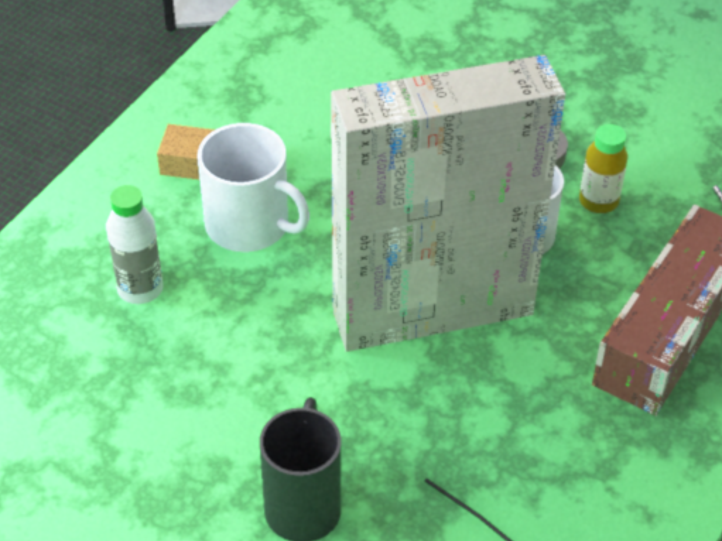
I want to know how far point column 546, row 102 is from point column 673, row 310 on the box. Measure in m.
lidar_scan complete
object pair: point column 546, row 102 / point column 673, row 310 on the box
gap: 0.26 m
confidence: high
0.26 m
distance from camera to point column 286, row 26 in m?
1.78 m
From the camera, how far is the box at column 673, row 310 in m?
1.41 m
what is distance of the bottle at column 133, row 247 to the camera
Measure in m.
1.44 m
